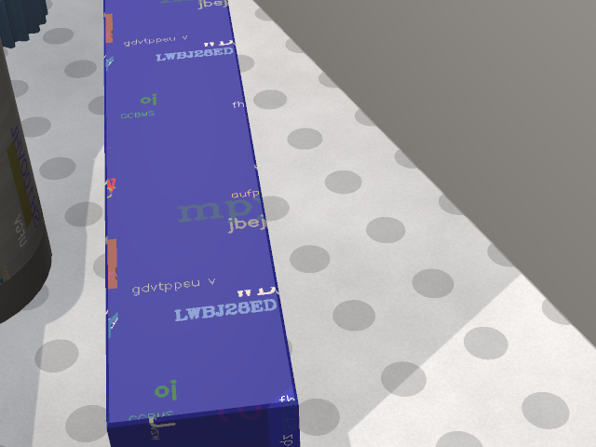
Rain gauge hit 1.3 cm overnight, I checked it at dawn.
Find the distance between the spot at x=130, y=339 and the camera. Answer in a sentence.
I'd say 28 cm.
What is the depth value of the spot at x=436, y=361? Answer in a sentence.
That's 32.4 cm.
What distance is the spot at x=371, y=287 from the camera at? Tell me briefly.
Close to 34.8 cm.
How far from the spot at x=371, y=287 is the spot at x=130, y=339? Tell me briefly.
roughly 9.6 cm
